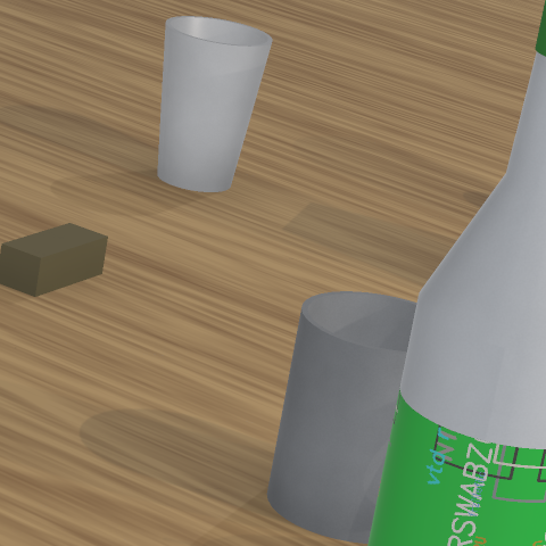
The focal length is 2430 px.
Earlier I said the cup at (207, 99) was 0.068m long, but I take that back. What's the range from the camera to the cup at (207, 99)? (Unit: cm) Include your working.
Actual span ≈ 11.9 cm
Endpoints: (180, 187), (222, 19)
Span in the image = √((222 - 180)² + (187 - 19)²) = 173 px
Distance from the camera = focal length × actual span / span in the image = 2430 × 11.9 / 173 = 167.2 cm
